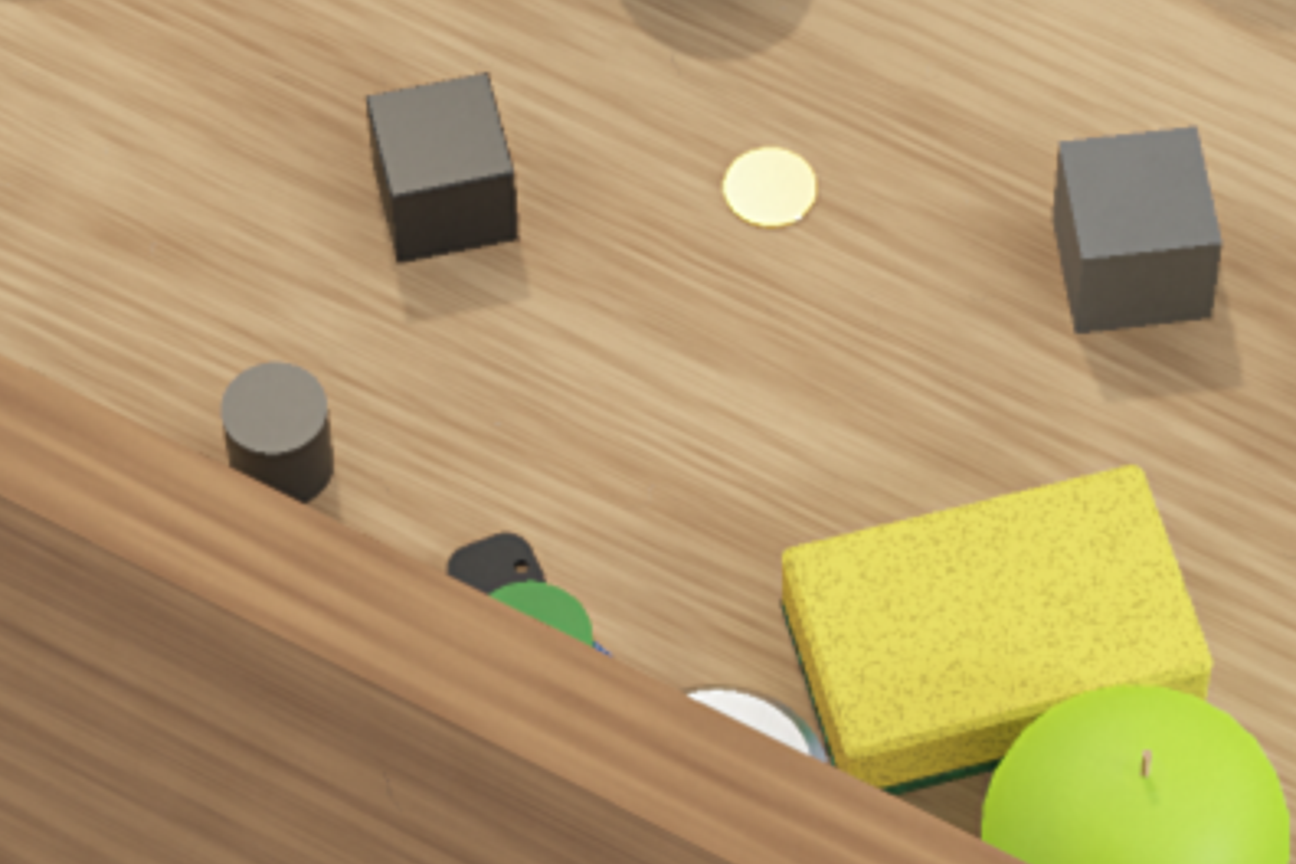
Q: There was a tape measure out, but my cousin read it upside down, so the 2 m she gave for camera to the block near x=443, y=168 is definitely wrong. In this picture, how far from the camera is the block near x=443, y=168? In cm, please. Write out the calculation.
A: Physical span ≈ 3.6 cm
Opposite edges: (376, 181), (508, 154)
Span in the image = √((508 − 376)² + (181 − 154)²) = 135 px
Focal length ≈ 5420 px
Distance from the camera = focal length × physical span ÷ span in the image = 5420 × 3.6 ÷ 135 = 144.5 cm
